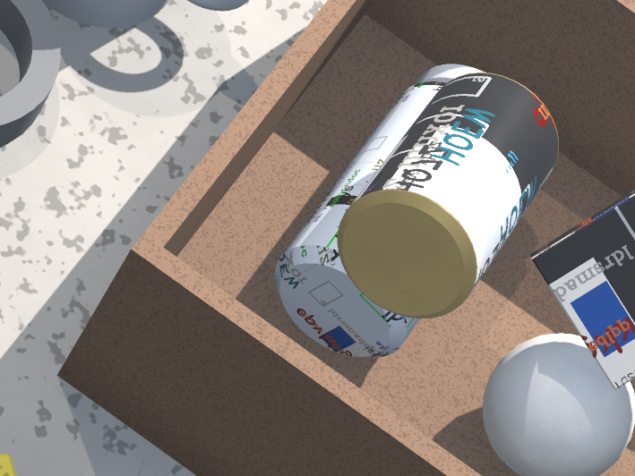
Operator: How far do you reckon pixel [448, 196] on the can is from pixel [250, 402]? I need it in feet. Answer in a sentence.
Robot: The segment joining pixel [448, 196] on the can and pixel [250, 402] has a length of 0.4ft.
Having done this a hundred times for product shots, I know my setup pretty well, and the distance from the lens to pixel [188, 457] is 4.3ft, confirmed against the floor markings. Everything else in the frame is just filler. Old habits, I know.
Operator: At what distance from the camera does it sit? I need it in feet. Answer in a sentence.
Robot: Pixel [188, 457] has a depth from the camera of 4.3ft.
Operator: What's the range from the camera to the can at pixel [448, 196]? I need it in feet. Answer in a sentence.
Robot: In camera coordinates, the can at pixel [448, 196] has a depth of 4.1ft.
